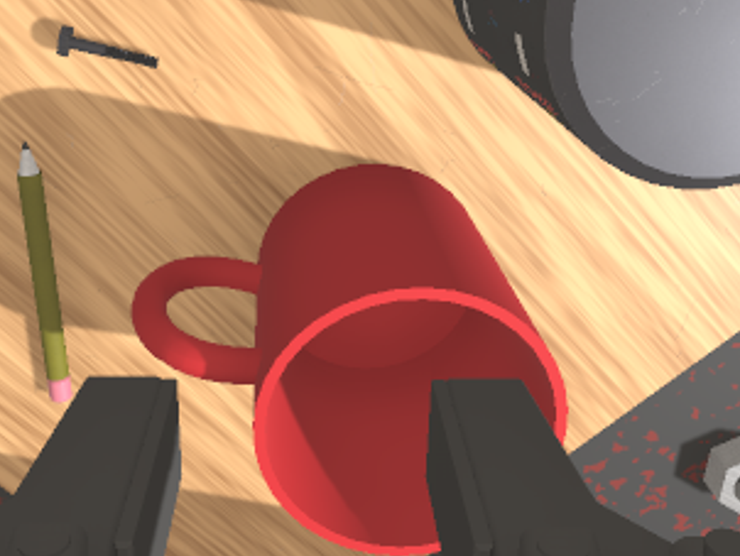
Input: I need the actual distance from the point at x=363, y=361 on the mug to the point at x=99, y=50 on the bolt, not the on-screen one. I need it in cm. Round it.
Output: 14 centimeters
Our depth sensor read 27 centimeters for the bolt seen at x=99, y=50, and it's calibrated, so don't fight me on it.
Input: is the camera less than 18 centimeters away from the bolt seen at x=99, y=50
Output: nope
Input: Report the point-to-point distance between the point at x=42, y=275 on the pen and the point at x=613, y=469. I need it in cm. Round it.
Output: 23 centimeters
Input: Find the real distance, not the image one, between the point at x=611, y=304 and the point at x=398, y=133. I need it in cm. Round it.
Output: 10 centimeters
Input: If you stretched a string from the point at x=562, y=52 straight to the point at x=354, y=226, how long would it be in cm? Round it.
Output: 9 centimeters
